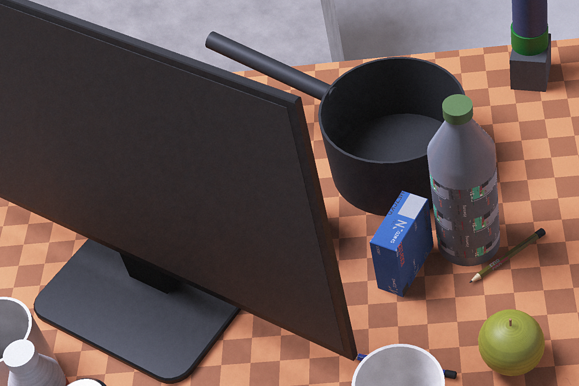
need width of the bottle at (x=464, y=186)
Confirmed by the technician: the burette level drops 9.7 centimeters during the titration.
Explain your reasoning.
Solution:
Depth: about 120.2 cm
Edges: (430, 183), (496, 177)
Span in pixels = sqrt((496 - 430)^2 + (183 - 177)^2) = 66 px
Focal length: about 1170 px
Actual span = depth * span in pixels / focal length = 120.2 * 66 / 1170 = 6.8 cm
